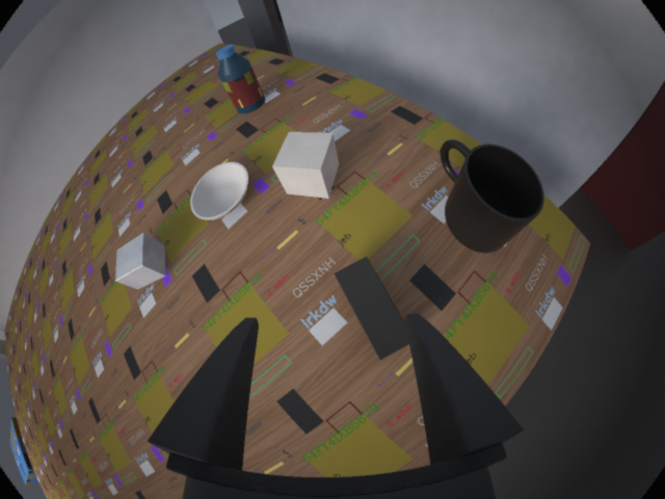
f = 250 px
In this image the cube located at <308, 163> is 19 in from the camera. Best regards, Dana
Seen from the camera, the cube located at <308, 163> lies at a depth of 19 in.
